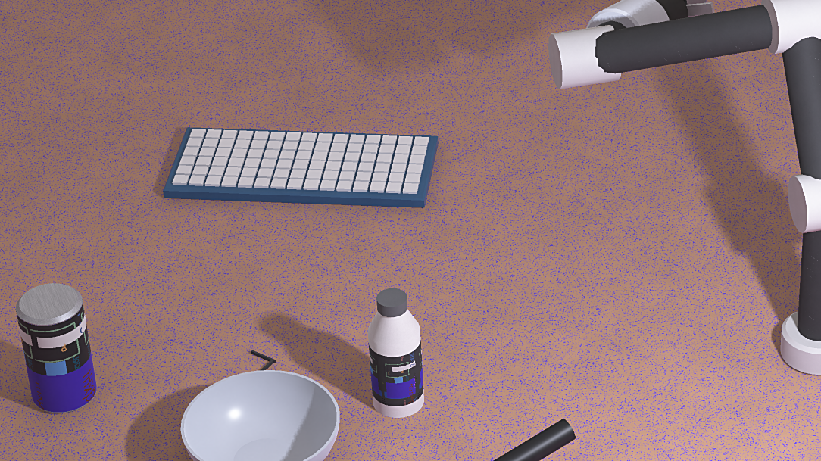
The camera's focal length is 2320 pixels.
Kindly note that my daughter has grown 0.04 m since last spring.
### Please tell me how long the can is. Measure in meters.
0.13

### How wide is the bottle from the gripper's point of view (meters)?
0.05

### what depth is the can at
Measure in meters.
2.3

